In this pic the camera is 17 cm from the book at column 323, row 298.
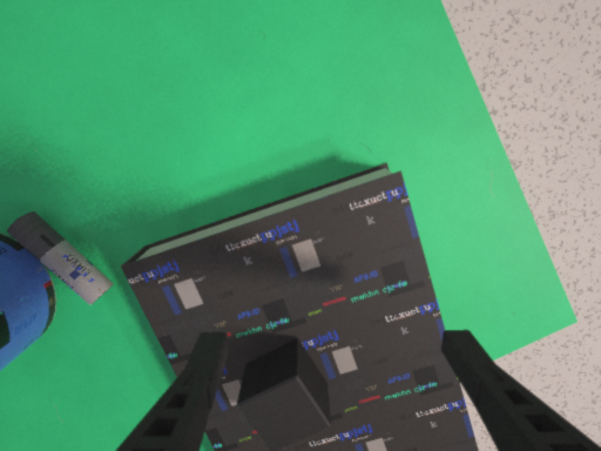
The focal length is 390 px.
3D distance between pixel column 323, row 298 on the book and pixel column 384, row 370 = 4.7 cm
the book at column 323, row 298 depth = 17 cm
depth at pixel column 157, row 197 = 18.6 cm
